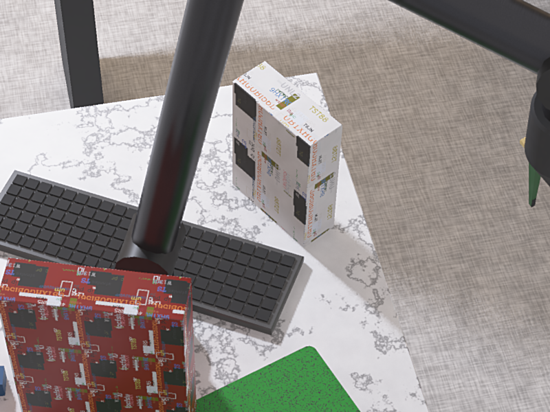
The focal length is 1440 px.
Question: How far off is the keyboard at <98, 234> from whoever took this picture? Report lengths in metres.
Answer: 1.97 m.

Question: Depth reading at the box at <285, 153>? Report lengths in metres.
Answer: 1.87 m.

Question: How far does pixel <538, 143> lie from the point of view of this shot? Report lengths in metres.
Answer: 1.36 m.

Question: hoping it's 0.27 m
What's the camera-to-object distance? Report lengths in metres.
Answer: 1.36 m.

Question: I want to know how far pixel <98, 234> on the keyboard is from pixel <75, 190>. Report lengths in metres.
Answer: 0.09 m.

